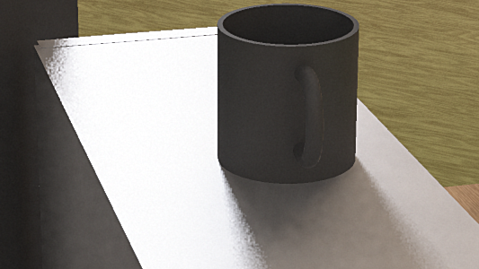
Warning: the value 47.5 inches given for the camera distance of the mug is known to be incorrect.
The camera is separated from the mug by 37.4 inches.
